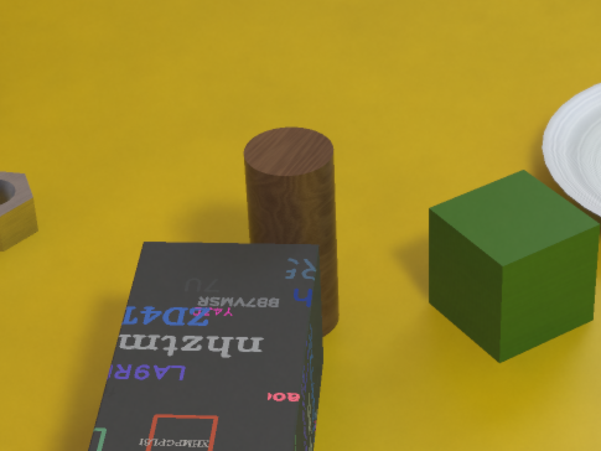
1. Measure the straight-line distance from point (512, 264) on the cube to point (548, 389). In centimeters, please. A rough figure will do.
6
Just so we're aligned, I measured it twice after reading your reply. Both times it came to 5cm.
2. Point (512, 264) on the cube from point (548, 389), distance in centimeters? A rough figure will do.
5
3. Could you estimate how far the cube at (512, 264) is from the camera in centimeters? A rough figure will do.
64
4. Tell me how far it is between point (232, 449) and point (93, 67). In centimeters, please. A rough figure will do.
35
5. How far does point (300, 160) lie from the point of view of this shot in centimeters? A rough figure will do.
64
